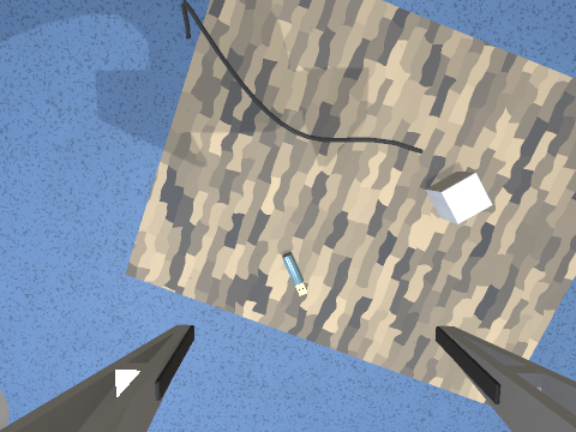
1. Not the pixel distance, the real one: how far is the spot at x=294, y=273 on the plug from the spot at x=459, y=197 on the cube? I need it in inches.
6.1 inches
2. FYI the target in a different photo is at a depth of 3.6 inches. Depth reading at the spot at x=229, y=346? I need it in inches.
12.7 inches
